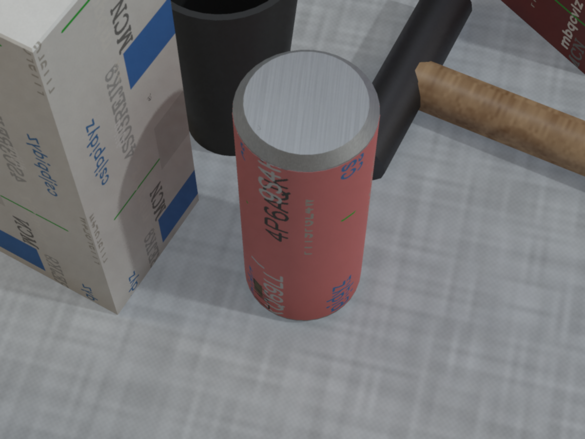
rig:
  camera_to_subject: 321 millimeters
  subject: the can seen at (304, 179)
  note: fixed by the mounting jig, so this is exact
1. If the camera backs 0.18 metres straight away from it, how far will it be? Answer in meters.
0.501 metres
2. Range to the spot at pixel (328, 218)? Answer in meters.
0.343 metres
